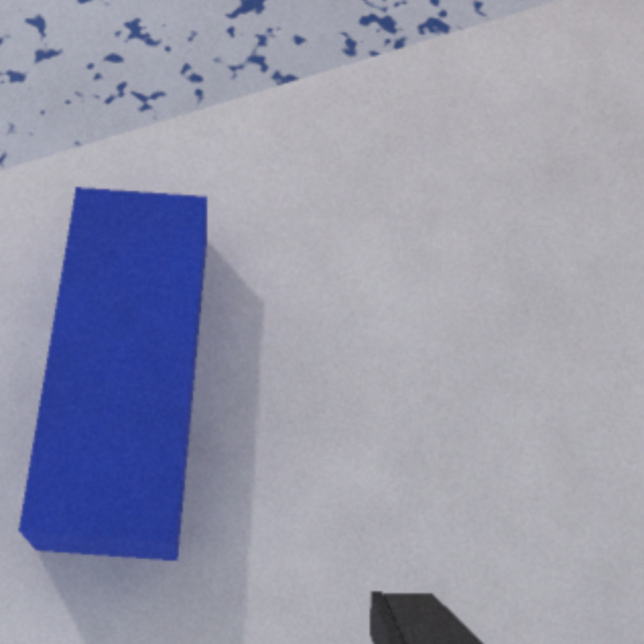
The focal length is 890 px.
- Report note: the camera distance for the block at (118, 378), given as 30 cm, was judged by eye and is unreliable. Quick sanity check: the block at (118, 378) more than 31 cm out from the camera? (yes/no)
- No
